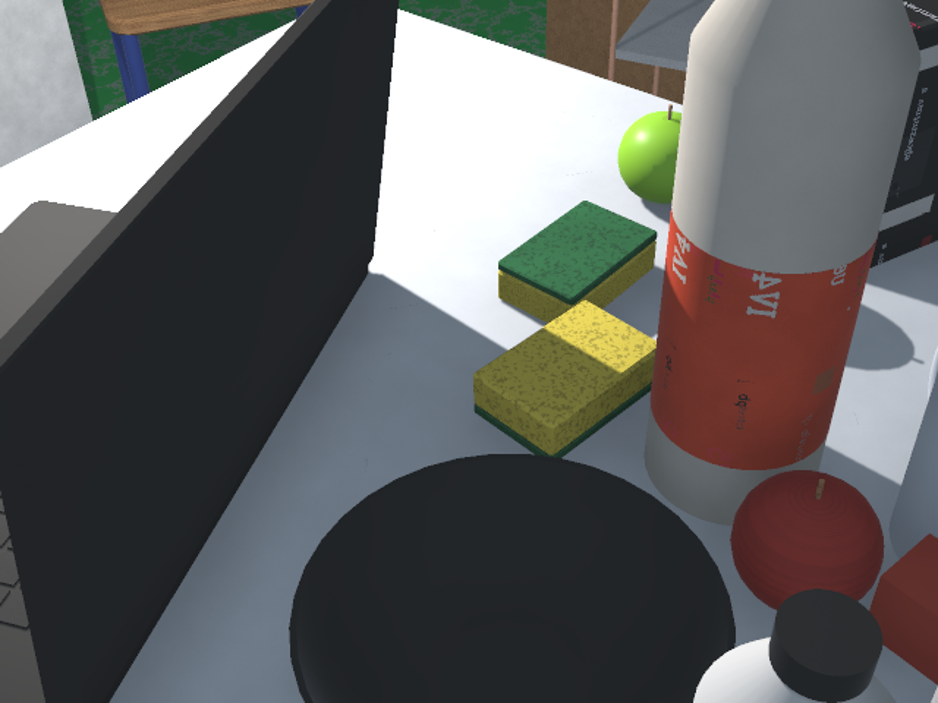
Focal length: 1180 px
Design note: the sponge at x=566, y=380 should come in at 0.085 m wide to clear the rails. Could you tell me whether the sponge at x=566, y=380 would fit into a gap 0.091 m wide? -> Yes.
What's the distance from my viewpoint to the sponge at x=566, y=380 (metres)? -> 0.62 m.
